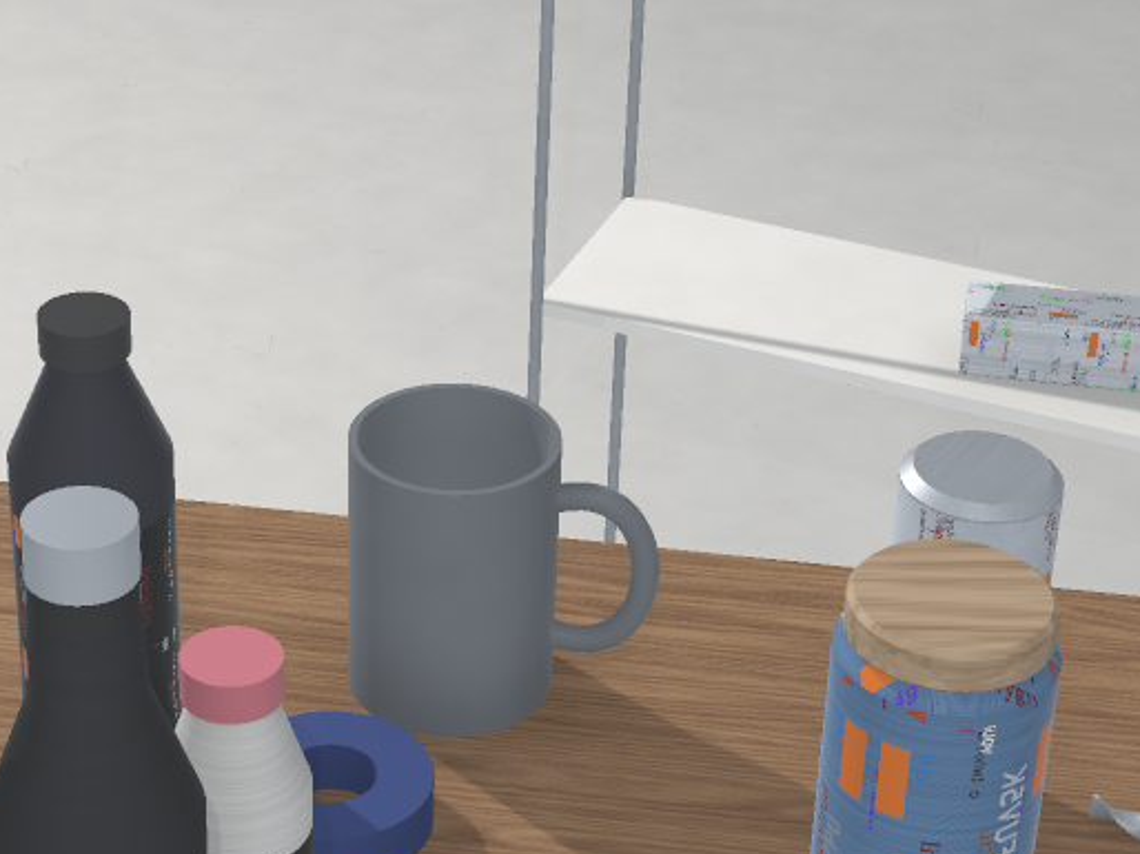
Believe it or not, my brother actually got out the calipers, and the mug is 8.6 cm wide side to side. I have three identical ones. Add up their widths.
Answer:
25.8 cm
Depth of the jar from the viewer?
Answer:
75.2 cm
